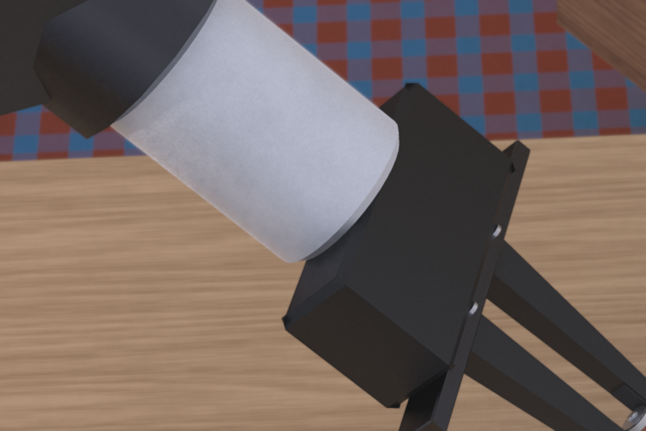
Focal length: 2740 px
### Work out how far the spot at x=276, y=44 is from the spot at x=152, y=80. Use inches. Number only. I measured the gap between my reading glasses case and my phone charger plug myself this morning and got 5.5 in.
1.6

